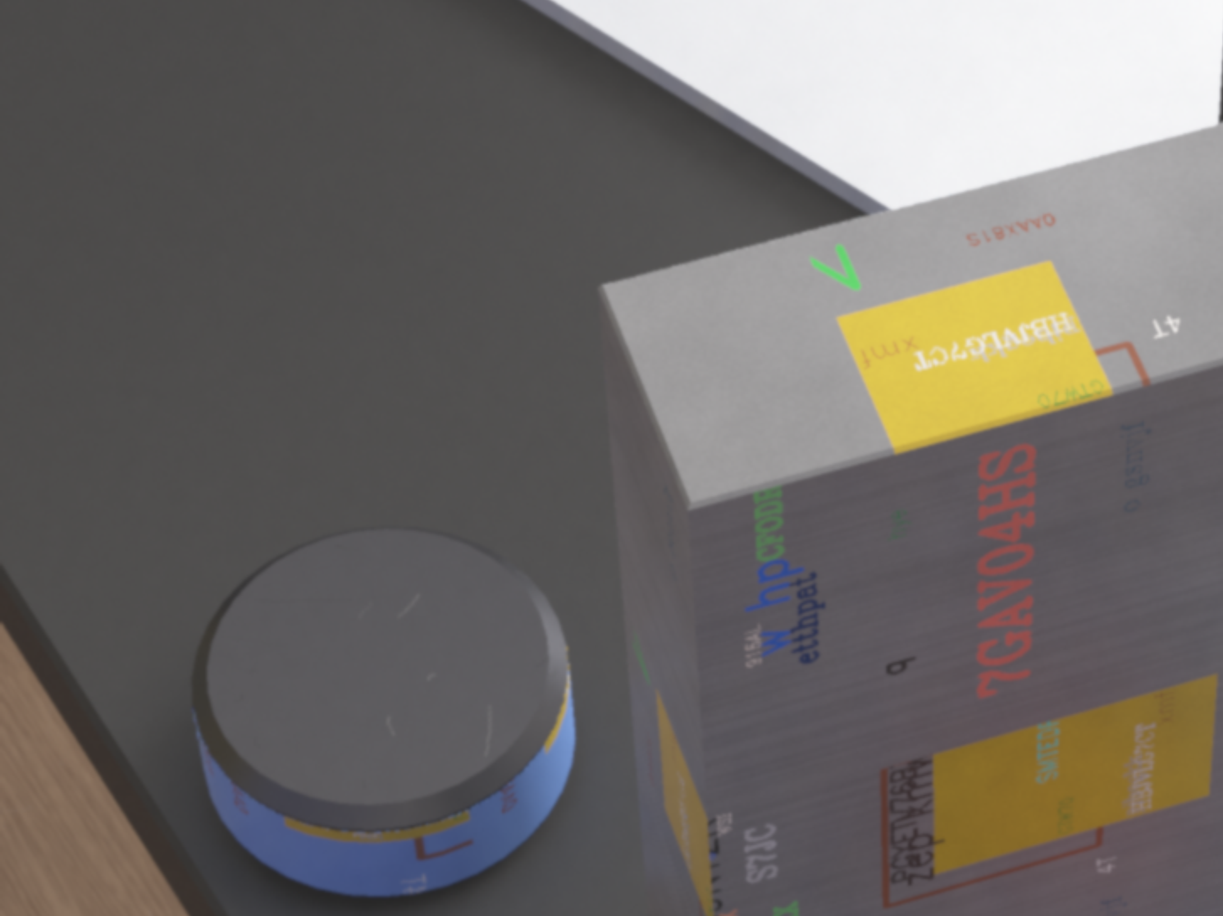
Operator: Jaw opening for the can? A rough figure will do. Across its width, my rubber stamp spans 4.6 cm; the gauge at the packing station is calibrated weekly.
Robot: Approximately 8 cm.
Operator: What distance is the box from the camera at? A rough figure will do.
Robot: It's about 93 cm away.
